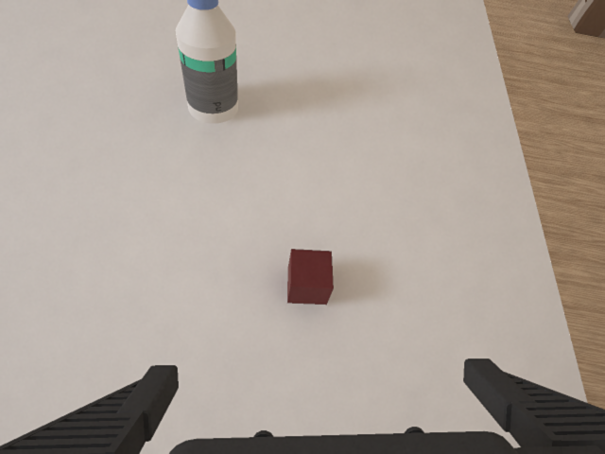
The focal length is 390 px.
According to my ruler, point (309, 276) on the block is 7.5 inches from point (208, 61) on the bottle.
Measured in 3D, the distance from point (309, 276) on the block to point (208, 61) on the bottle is 7.5 inches.
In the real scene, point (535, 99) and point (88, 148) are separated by 58.8 inches, point to point.
